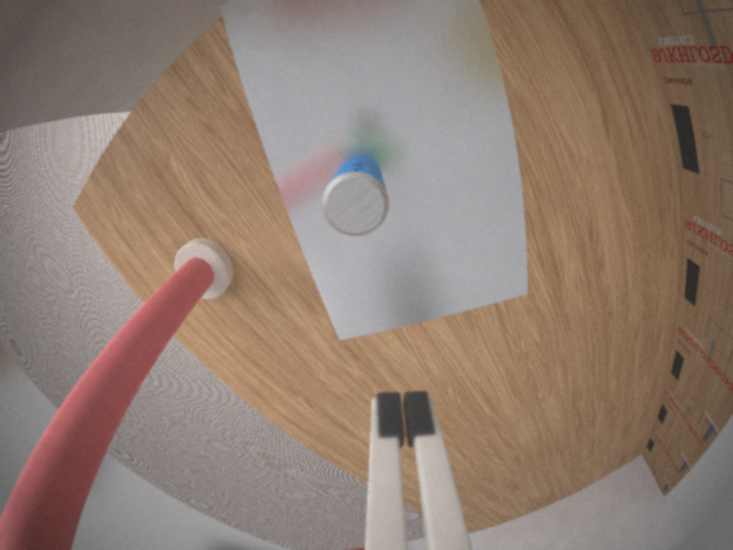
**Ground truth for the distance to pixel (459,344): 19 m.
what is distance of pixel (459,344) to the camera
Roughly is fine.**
19 m can't be right. It looks like about 19 inches.

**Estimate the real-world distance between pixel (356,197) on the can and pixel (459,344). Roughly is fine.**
about 13 inches

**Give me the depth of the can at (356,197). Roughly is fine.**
about 9 inches

